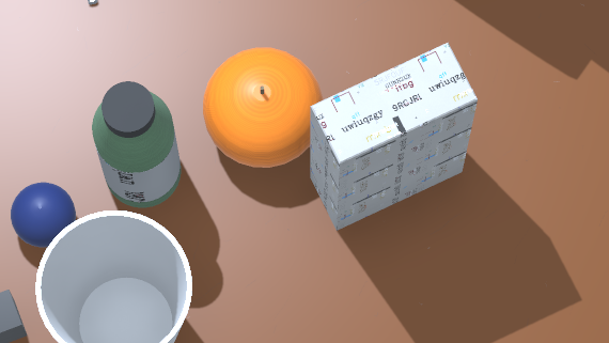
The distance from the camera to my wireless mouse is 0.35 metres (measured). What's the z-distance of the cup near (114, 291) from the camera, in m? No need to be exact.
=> approx. 1.7 metres
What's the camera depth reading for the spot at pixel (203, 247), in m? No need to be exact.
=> approx. 1.7 metres
